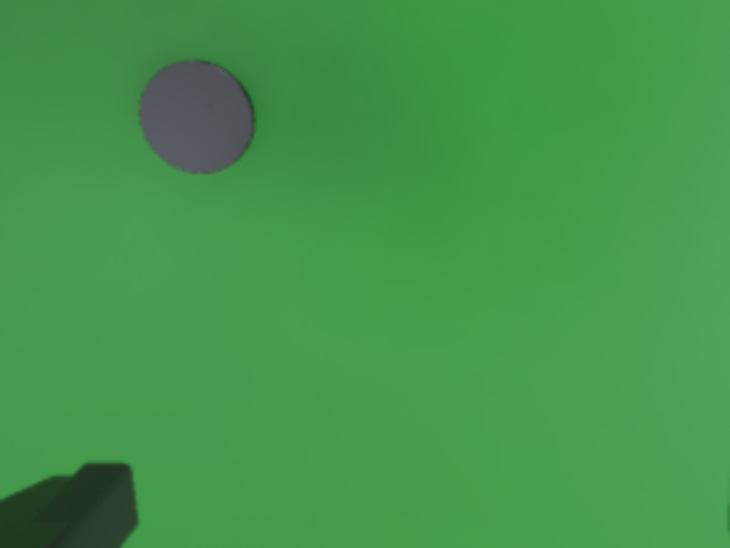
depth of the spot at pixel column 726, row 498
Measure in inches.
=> ~7.3 inches.
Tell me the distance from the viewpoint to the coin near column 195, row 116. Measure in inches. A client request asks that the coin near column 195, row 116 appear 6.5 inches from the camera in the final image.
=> ~7 inches.
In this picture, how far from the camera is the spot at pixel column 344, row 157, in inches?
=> ~7 inches.
